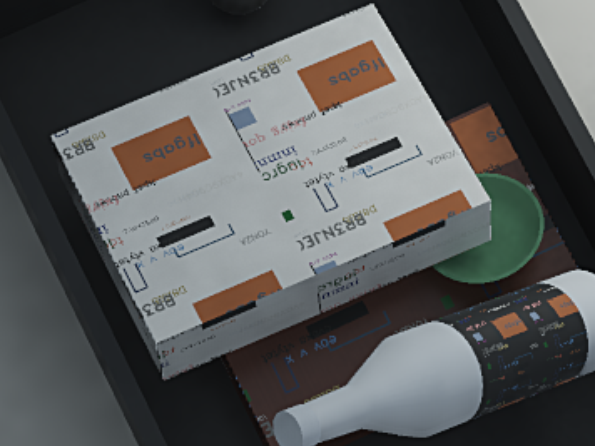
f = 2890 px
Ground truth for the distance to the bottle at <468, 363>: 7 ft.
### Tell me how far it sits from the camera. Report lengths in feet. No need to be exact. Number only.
7

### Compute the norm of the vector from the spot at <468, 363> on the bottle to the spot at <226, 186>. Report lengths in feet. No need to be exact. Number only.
1

